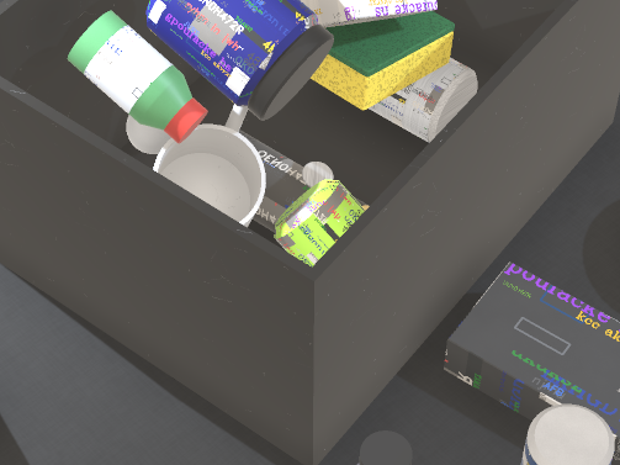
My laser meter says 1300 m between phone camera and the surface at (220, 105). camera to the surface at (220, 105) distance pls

I think there's been a mix-up: it looks like 1326mm, not 1300 m.

